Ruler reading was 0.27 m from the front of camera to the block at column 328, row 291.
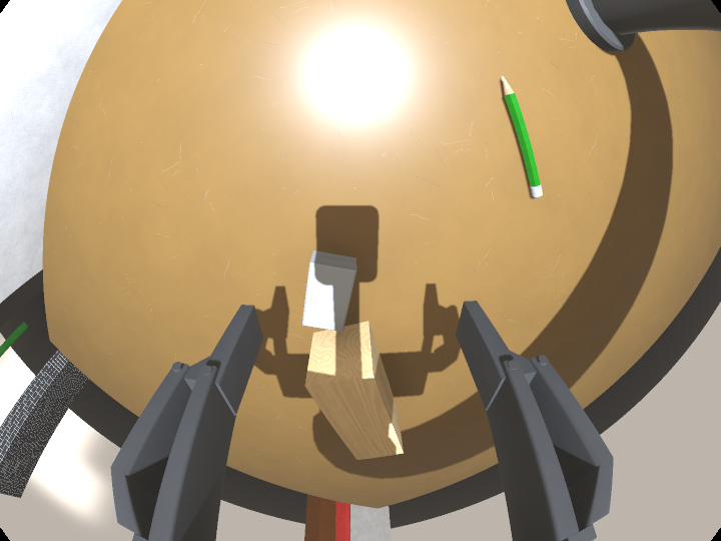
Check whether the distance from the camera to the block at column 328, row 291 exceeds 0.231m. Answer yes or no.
Yes.

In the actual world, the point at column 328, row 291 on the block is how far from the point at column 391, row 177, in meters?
0.125

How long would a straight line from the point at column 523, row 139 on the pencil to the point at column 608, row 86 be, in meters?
0.179

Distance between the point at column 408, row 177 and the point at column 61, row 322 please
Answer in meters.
0.733

